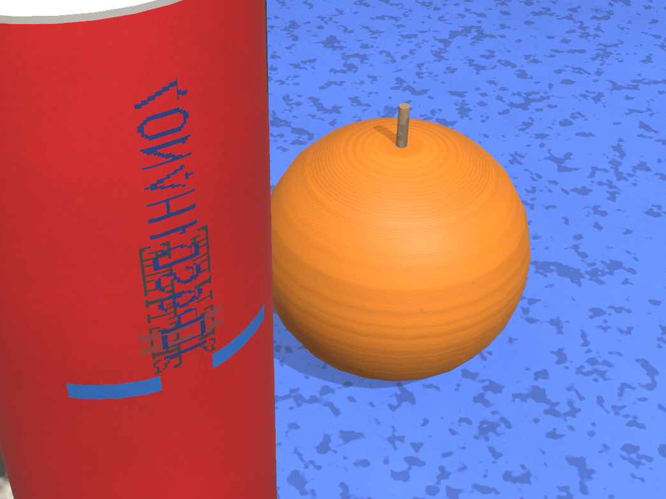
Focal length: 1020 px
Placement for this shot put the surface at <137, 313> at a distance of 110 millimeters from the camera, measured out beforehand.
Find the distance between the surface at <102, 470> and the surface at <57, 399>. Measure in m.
0.013m
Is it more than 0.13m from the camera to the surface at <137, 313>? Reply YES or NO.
NO
